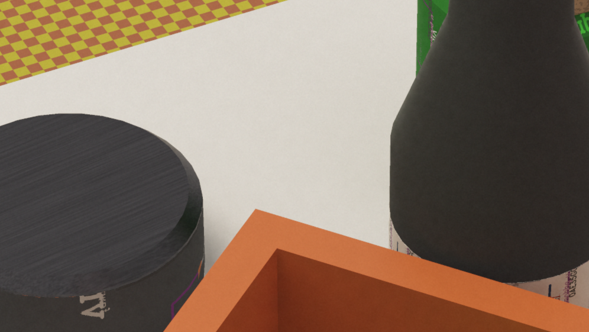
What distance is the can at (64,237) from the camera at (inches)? 39.1 in.
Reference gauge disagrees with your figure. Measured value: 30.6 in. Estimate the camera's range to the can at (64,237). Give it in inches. 30.6 in.
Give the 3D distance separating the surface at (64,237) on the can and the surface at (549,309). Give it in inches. 6.3 in.
